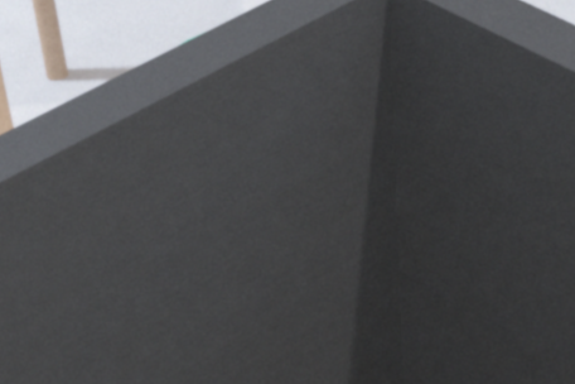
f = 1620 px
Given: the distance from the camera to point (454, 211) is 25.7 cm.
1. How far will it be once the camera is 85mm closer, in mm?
172
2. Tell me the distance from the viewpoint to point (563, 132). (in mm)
228
